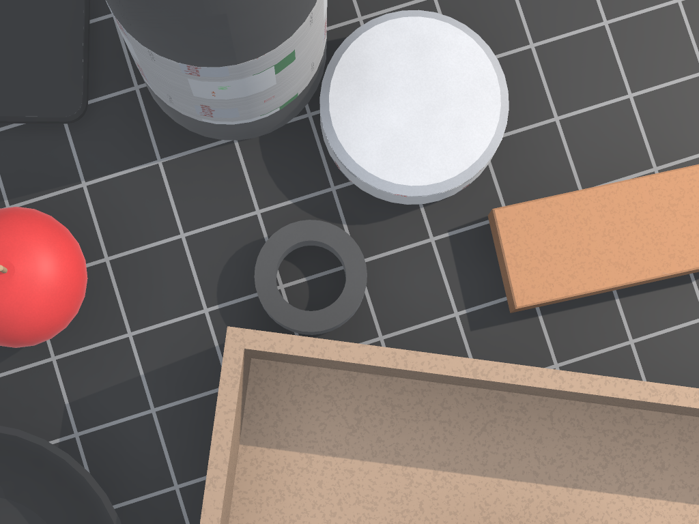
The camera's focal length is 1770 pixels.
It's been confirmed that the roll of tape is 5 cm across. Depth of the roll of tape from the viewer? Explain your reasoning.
True size ~ 5.0 cm (as stated)
Edges: (260, 302), (361, 251)
Size in the image = sqrt((361 - 260)**2 + (302 - 251)**2) = 113 px
Distance = focal length * true size / size in the image = 1770 * 5.0 / 113 = 78.3 cm
